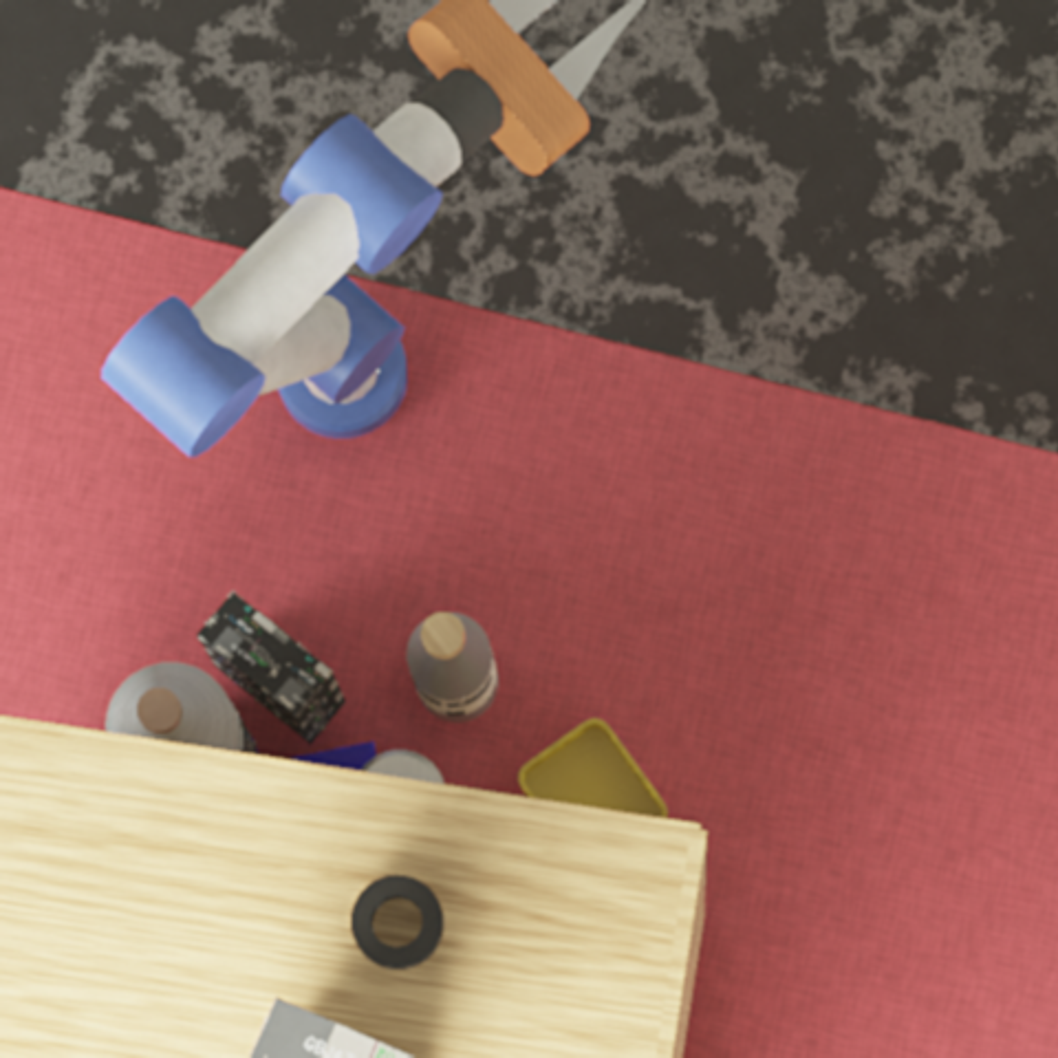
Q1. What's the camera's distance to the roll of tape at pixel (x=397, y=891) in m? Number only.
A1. 3.23

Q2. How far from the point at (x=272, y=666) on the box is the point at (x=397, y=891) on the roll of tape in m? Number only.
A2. 0.46

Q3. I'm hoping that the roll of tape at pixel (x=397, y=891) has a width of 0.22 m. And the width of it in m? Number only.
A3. 0.06

